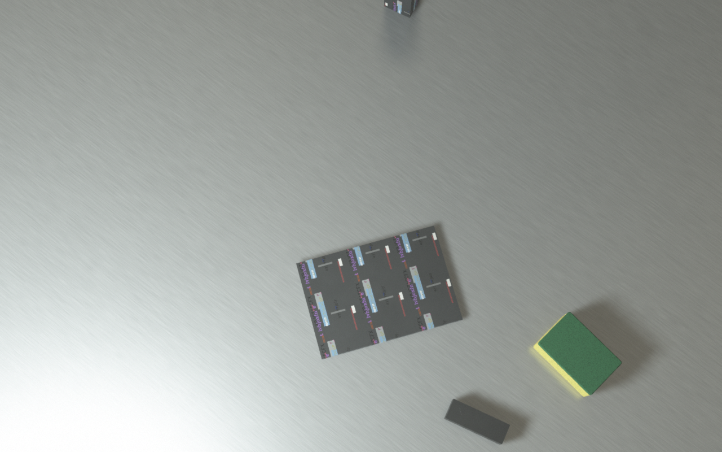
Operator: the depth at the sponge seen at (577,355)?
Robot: approx. 1.21 m
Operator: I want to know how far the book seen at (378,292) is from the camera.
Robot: approx. 1.27 m
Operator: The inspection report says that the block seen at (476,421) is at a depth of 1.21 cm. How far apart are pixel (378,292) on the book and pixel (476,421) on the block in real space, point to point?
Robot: approx. 0.21 m
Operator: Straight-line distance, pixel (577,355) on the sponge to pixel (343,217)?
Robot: approx. 0.37 m
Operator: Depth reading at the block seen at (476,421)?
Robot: I think there's been a mix-up: it looks like 1.21 m, not 1.21 cm.
